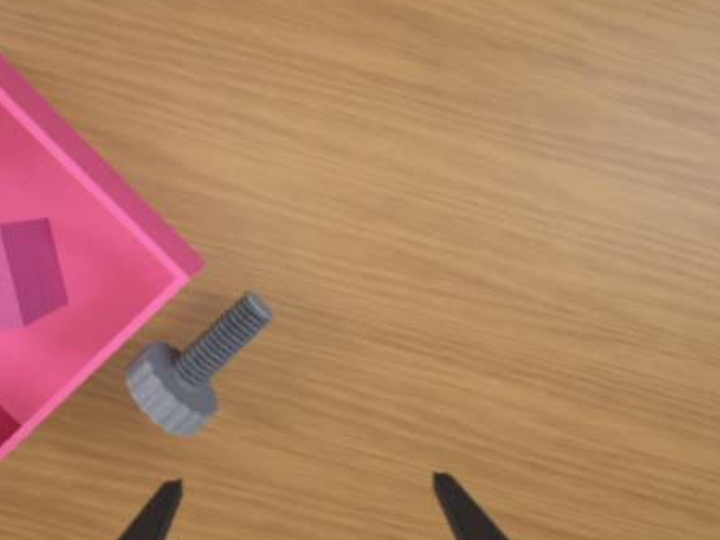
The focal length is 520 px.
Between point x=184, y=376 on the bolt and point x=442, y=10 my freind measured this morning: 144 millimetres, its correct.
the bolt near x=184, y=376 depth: 159 millimetres
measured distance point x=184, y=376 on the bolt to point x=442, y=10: 144 millimetres
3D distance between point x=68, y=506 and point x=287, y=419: 85 millimetres
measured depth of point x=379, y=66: 172 millimetres
